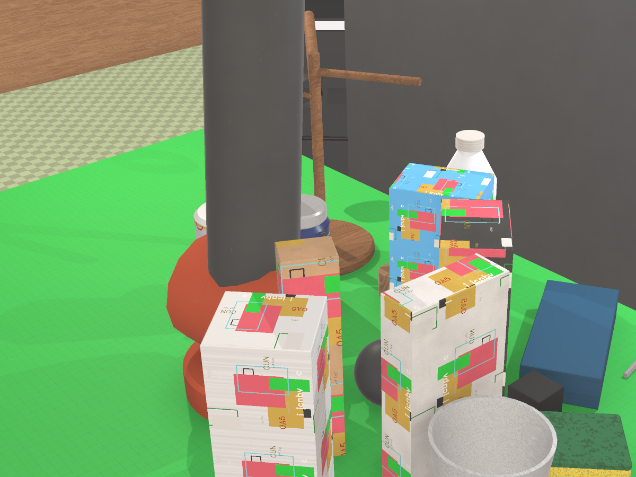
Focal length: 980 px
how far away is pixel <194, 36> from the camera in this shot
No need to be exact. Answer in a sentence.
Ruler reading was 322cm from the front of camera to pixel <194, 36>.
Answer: That's given as 322cm.
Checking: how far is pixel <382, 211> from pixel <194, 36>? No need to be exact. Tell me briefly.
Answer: 245cm
